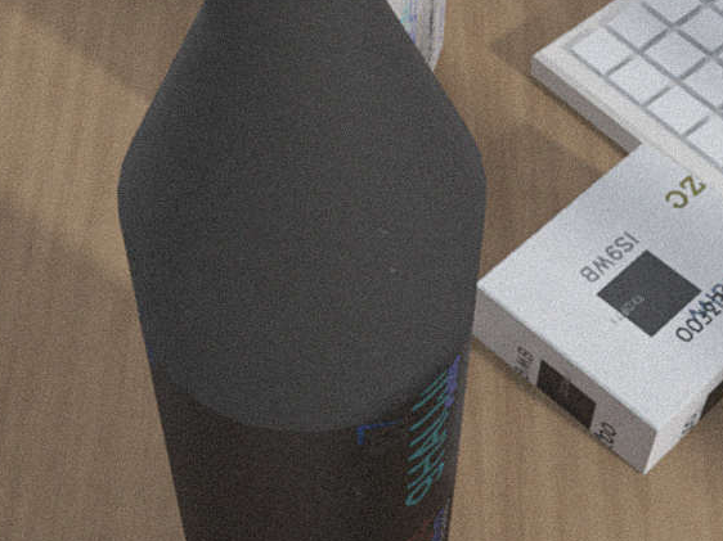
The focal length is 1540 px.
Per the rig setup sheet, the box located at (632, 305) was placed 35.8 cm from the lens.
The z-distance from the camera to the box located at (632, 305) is 35.8 cm.
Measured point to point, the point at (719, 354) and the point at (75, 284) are 15.8 cm apart.
